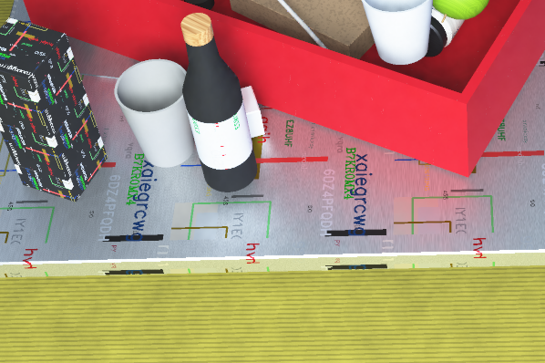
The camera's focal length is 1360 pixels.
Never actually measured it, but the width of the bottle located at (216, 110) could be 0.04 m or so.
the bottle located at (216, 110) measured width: 0.06 m
